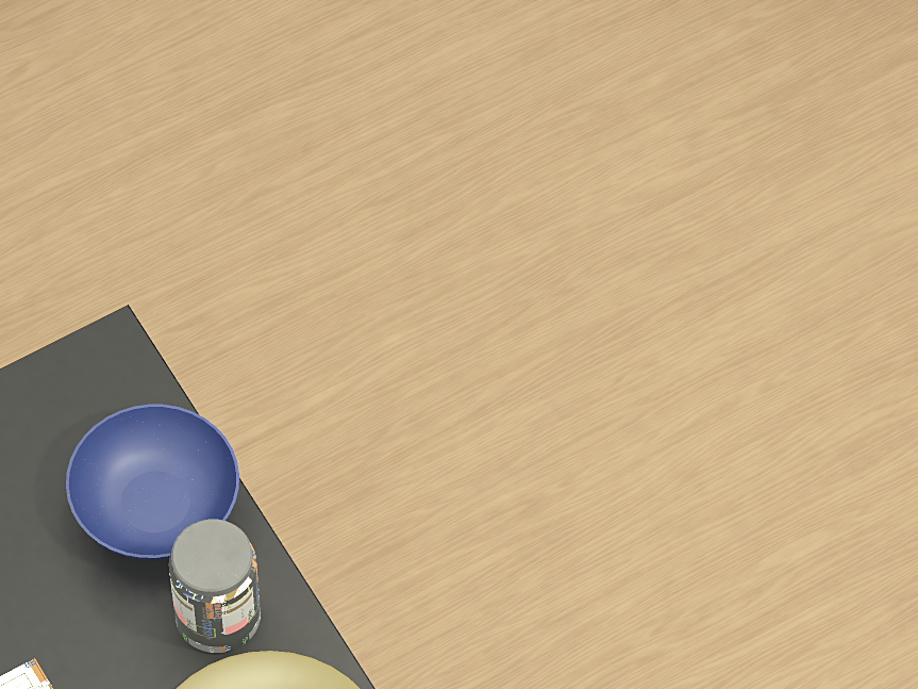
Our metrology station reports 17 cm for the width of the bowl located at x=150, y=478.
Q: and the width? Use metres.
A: 0.17 m
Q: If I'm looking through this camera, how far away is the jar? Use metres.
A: ~3.61 m
